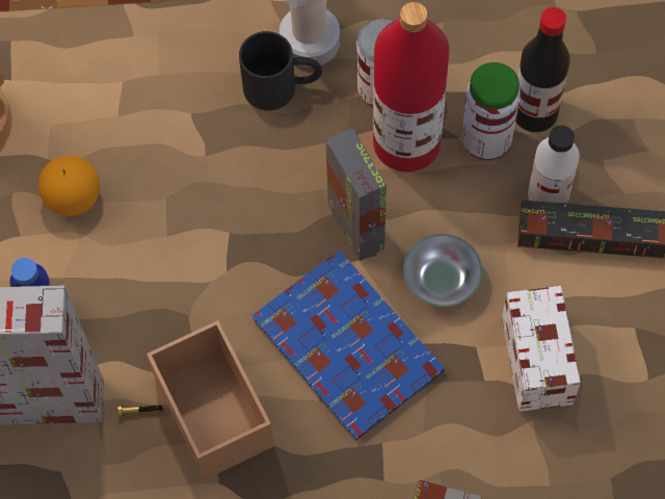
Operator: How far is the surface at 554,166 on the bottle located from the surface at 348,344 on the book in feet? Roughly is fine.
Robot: 1
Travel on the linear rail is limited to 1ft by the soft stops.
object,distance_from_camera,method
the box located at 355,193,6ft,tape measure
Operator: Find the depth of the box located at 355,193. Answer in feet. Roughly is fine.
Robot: 6
